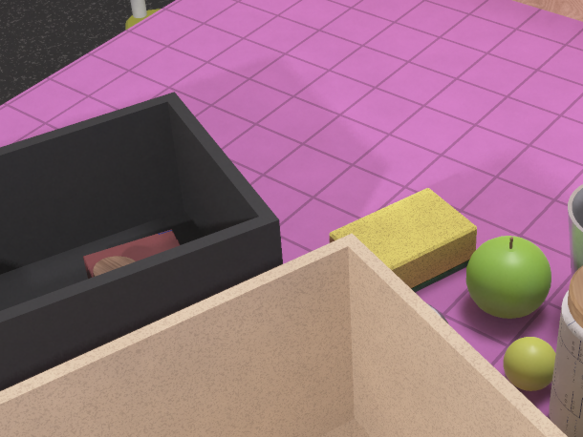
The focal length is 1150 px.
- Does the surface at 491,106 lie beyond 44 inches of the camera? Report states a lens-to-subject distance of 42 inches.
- nope
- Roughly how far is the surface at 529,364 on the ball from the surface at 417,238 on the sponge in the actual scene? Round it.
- about 6 inches
